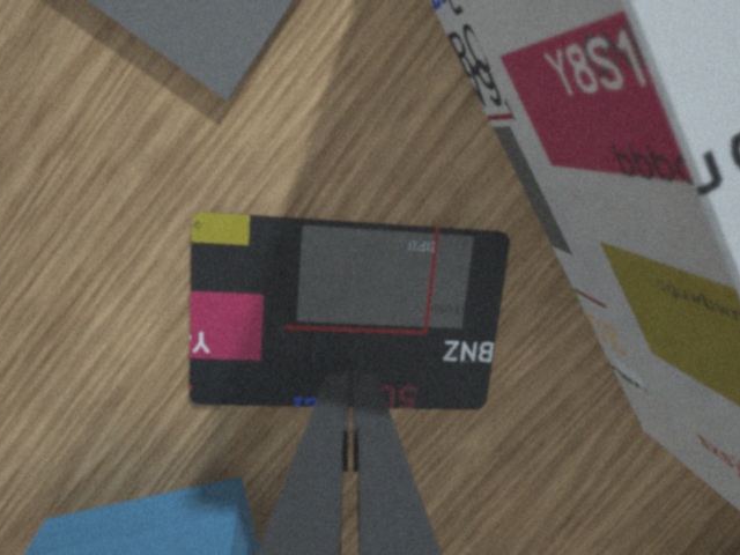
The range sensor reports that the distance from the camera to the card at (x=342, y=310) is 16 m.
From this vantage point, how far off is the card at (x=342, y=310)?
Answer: That 16 m doesn't fit this picture. I'd estimate 15.7cm.
